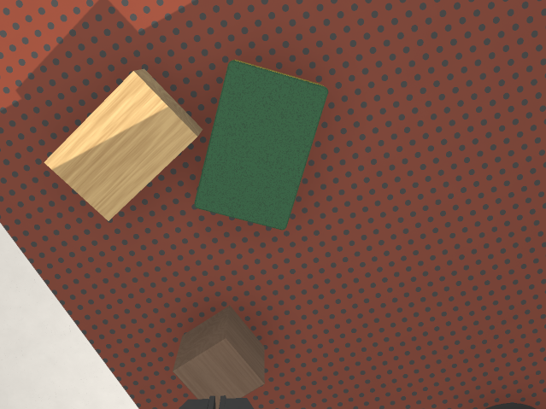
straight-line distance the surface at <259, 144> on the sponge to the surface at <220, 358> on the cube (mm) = 156
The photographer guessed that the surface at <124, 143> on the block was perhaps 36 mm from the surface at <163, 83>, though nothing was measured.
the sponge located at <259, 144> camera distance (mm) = 324
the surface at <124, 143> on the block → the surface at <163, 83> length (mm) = 52
